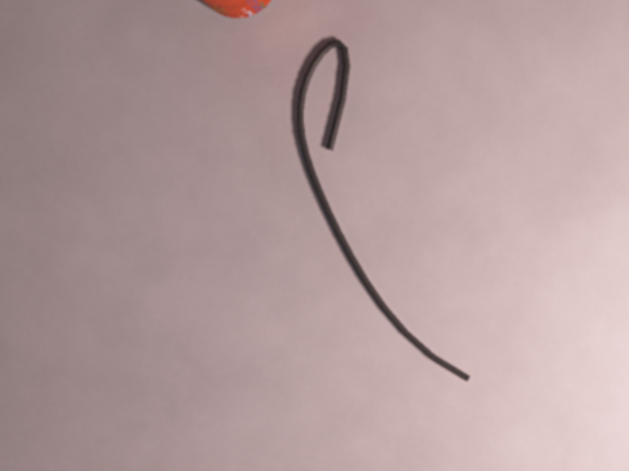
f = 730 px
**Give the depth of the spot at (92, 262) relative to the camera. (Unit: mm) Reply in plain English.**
Seen from the camera, the spot at (92, 262) lies at a depth of 508 mm.

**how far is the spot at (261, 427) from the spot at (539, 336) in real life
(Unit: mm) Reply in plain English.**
From the spot at (539, 336) to the spot at (261, 427) it is 199 mm.

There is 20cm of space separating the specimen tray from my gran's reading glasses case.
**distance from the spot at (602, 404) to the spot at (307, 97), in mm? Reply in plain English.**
In the real scene, the spot at (602, 404) and the spot at (307, 97) are separated by 281 mm, point to point.

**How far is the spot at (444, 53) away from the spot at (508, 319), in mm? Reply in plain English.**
A string stretched from the spot at (444, 53) to the spot at (508, 319) would measure 176 mm.

